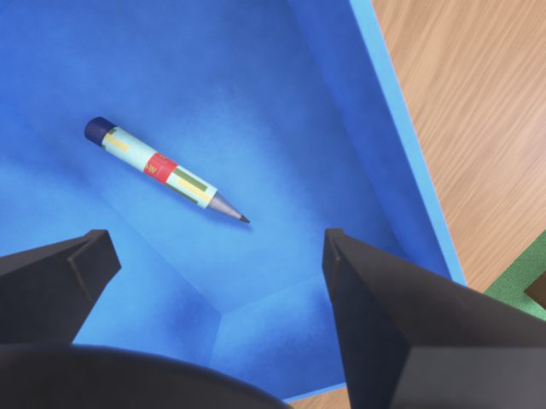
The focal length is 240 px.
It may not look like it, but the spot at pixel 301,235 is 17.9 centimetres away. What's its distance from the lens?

17.9 centimetres

